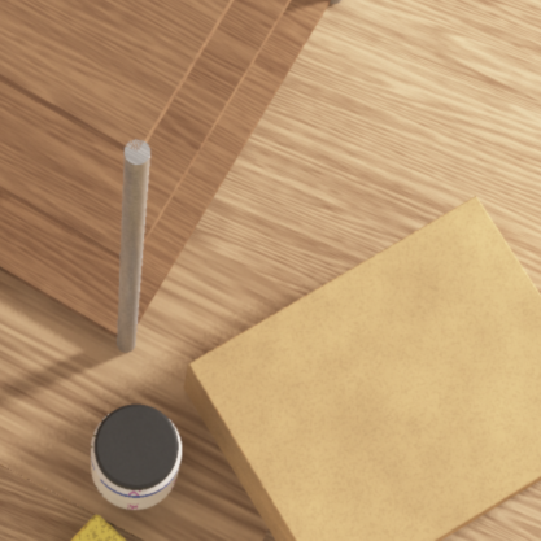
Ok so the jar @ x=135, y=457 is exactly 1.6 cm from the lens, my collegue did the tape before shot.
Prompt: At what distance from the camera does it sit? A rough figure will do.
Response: I think there's been a mix-up: it looks like 1.6 m, not 1.6 cm.

